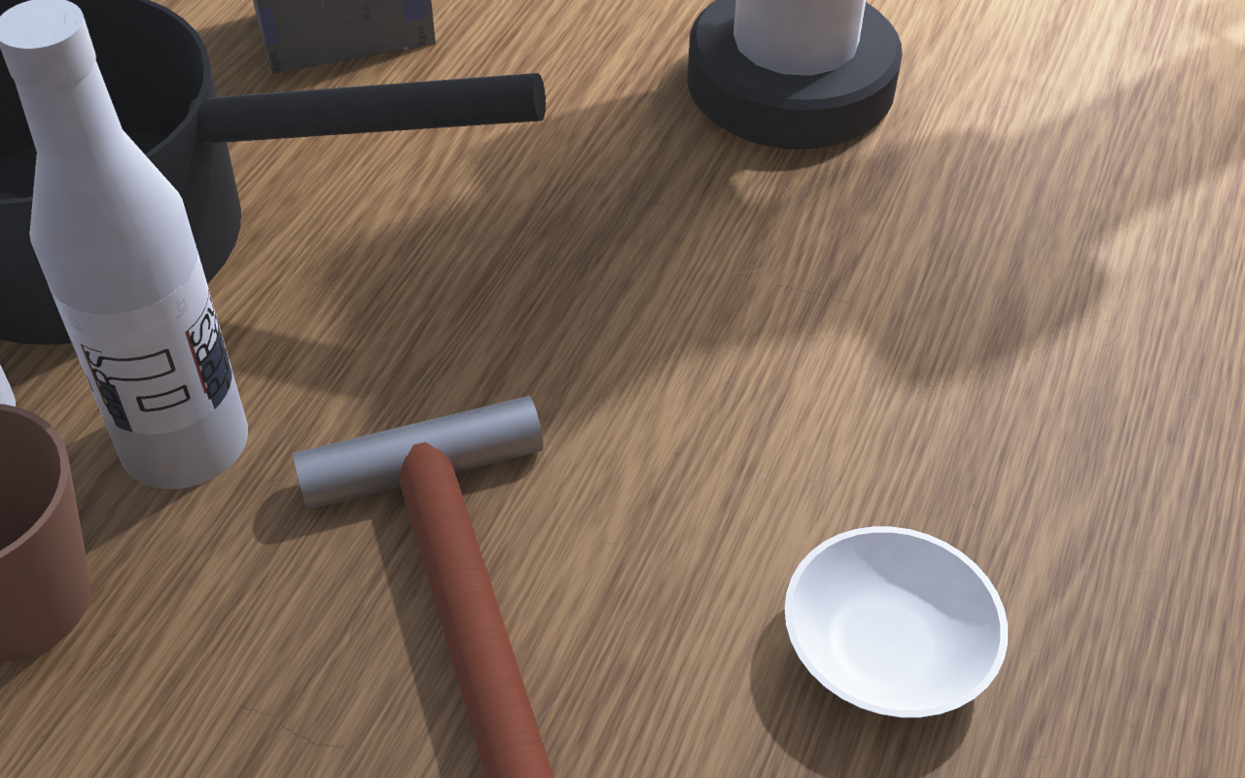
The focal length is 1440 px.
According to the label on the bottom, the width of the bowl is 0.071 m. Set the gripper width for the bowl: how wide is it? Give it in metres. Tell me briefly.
In reality, the bowl is 0.071 m wide.

